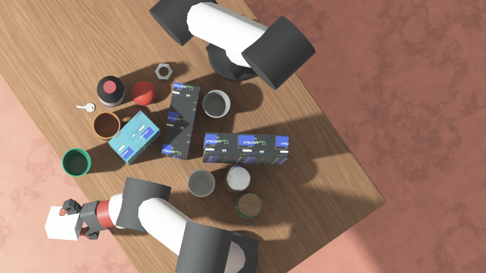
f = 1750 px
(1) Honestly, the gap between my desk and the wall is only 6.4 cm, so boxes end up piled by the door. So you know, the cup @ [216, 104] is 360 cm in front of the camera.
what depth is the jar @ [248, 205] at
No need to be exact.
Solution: 350 cm
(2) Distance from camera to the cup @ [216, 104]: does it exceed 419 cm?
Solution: no
